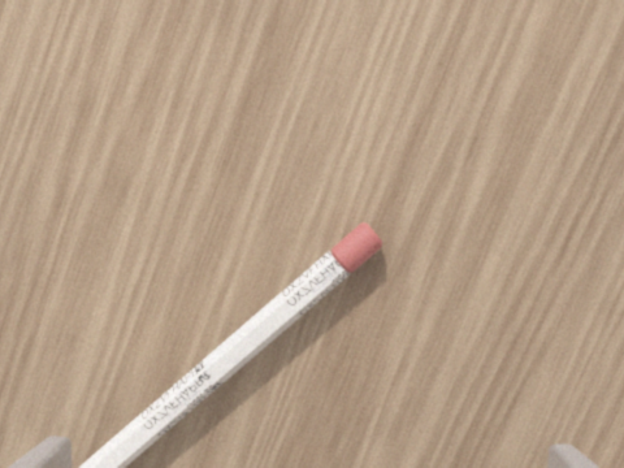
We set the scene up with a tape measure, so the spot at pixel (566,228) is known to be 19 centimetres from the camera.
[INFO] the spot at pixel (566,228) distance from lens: 19 centimetres
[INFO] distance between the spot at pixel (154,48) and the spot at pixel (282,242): 7.6 centimetres
